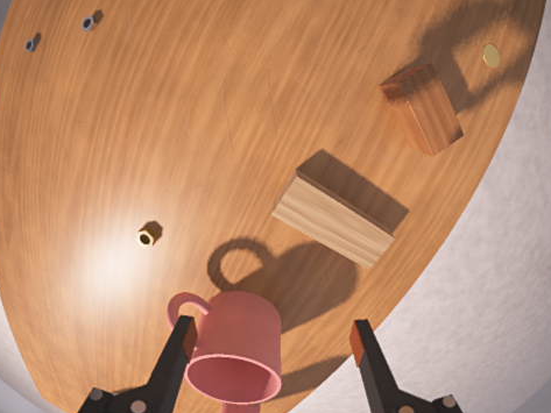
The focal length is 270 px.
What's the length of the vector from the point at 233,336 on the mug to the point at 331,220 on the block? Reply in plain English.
roughly 4.6 in
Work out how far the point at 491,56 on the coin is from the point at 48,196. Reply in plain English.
roughly 17.3 in
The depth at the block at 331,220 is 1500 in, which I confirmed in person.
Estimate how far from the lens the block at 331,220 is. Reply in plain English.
It looks closer to 7.6 in, so I'd double-check that 1500 in.
